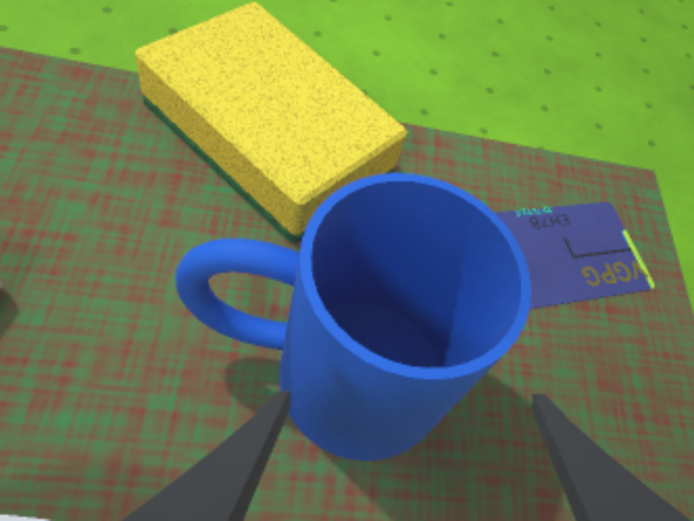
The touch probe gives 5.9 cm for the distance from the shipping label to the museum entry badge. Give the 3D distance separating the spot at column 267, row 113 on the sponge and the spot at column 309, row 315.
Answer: 12.9 cm.
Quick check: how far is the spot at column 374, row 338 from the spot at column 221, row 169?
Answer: 10.3 cm.
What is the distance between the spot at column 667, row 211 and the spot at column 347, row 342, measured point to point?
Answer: 24.6 cm.
